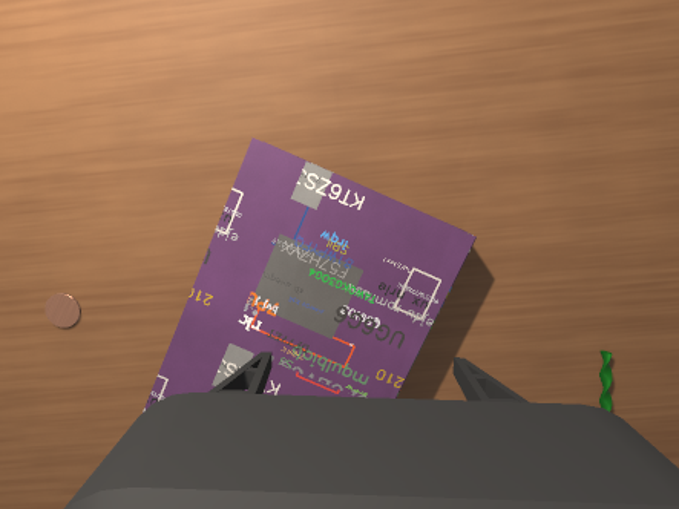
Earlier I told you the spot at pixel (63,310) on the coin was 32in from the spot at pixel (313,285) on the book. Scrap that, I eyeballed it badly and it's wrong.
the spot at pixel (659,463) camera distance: 2.6in.
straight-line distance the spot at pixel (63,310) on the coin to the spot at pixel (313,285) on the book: 7.3in.
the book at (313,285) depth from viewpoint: 9.9in.
